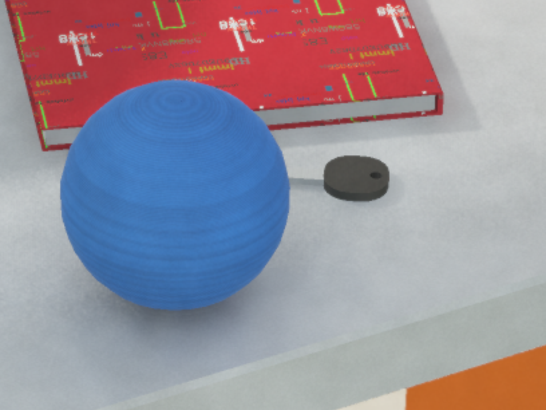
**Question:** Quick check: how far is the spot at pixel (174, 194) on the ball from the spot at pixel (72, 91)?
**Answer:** Approximately 142 millimetres

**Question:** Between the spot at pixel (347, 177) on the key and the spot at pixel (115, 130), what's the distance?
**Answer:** Approximately 119 millimetres

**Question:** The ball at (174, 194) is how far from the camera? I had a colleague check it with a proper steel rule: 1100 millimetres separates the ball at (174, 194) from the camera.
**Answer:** 1100 millimetres

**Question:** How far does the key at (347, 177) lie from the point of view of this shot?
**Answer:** Approximately 1200 millimetres

